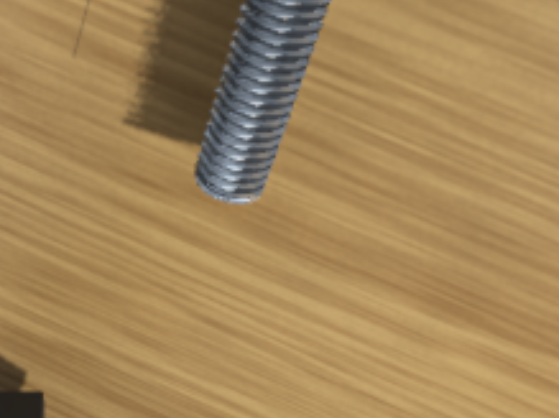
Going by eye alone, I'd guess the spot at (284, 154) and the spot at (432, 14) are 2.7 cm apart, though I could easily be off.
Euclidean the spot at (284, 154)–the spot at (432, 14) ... 2.2 cm
